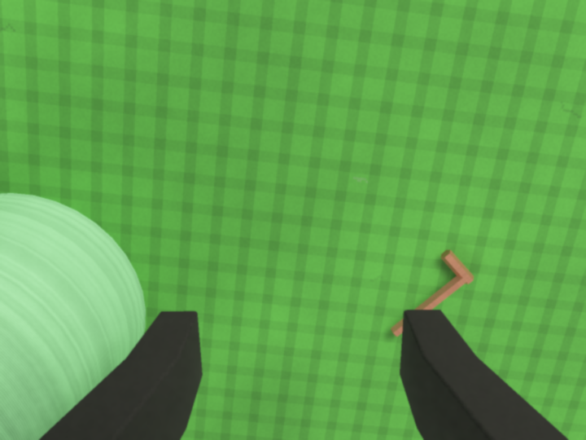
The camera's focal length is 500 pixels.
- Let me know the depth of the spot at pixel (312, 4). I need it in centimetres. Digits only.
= 15.1
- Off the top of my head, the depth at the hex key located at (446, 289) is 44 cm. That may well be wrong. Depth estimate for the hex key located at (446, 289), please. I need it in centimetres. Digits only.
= 17.5
